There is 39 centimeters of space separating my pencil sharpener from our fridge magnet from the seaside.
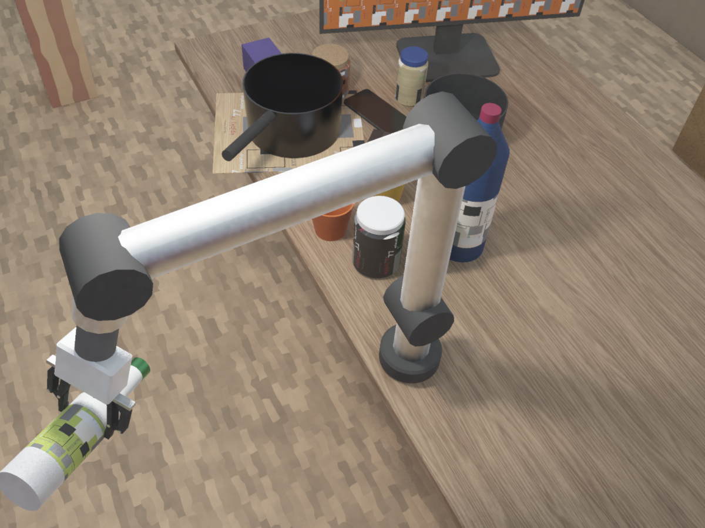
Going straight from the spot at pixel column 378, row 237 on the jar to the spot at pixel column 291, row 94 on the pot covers 53.5 centimeters.
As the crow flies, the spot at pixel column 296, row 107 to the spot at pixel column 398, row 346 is 67.3 centimeters.
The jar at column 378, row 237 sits 119.2 centimeters from the camera.
